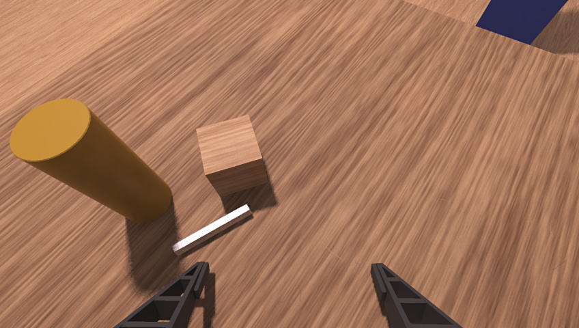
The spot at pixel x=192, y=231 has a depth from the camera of 16.5 cm.
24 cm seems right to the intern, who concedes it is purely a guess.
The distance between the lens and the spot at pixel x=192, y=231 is 16.5 cm.
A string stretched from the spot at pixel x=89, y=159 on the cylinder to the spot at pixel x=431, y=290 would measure 17.2 cm.
